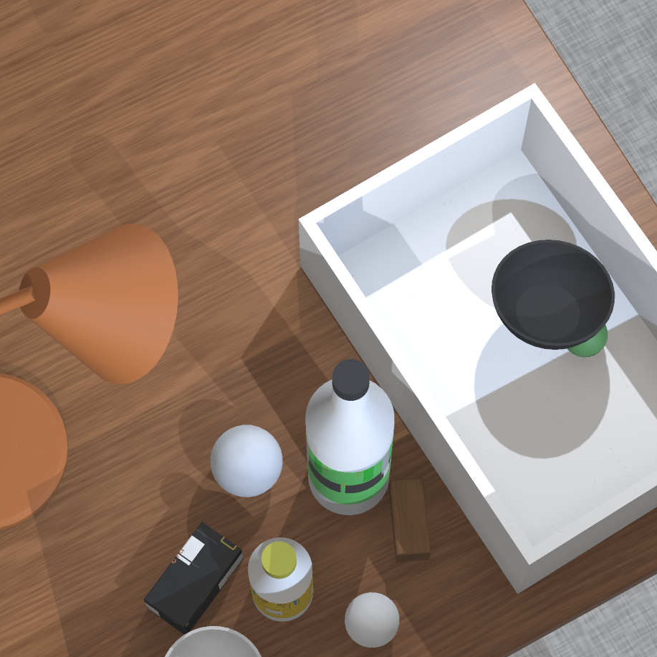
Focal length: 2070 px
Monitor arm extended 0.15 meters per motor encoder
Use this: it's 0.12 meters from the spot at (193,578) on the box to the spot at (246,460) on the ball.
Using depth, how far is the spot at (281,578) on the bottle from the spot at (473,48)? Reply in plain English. Straight line: 0.63 meters.
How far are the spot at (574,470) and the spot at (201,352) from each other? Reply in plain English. 0.38 meters
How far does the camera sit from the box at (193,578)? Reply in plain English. That's 1.93 meters.
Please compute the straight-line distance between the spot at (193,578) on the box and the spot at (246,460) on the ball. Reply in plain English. Straight line: 0.12 meters.
